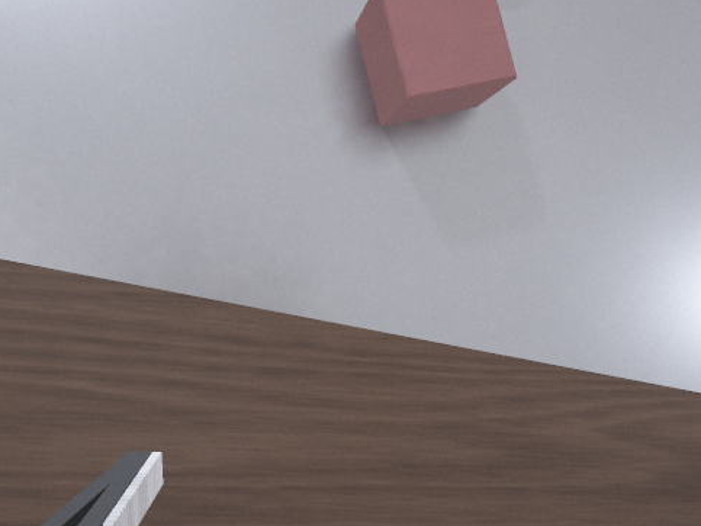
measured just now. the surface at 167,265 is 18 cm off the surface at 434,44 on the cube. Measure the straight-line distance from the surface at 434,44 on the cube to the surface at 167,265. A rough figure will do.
18 cm.
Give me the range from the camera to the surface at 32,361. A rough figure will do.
38 cm.
